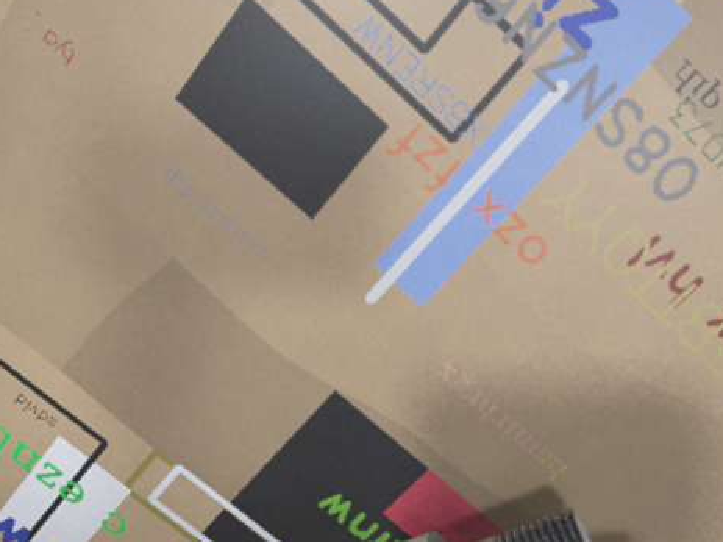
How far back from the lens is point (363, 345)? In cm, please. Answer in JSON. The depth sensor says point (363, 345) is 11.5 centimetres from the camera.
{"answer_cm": 11.5}
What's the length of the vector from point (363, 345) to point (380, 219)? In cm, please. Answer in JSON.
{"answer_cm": 2.8}
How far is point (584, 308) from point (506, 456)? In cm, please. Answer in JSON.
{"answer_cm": 3.9}
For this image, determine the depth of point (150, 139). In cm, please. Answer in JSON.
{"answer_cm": 11.5}
